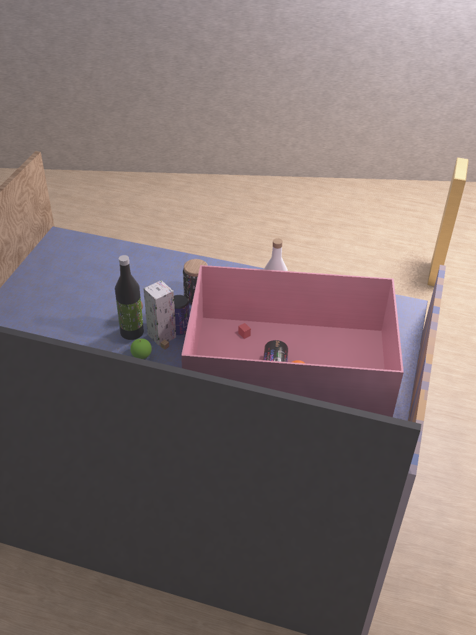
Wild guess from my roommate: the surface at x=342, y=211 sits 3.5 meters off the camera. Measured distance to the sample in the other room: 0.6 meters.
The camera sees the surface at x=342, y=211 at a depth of 4.4 meters.
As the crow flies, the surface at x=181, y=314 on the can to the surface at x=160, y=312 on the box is 0.1 meters.
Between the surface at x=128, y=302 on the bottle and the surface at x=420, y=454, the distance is 1.5 meters.
